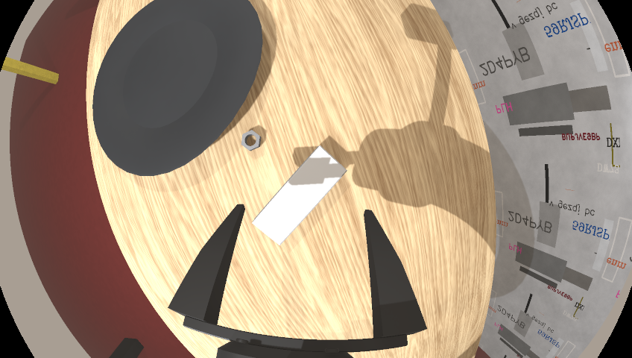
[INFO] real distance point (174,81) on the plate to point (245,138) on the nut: 10.5 cm
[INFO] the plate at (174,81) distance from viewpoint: 16.3 cm
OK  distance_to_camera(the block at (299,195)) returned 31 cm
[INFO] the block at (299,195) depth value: 31 cm
